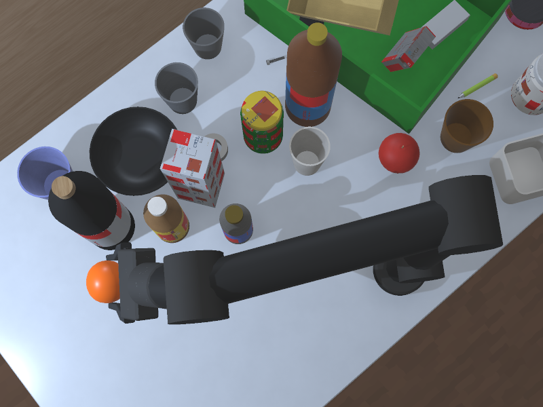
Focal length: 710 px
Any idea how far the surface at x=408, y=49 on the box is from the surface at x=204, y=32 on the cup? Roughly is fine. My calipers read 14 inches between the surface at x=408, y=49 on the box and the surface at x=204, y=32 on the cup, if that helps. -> In the real scene, the surface at x=408, y=49 on the box and the surface at x=204, y=32 on the cup are separated by 14 inches, point to point.
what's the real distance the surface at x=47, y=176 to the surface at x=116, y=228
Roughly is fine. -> The 3D distance between the surface at x=47, y=176 and the surface at x=116, y=228 comes to 8 inches.
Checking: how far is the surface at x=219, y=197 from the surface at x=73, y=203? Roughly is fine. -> Going straight from the surface at x=219, y=197 to the surface at x=73, y=203 covers 12 inches.
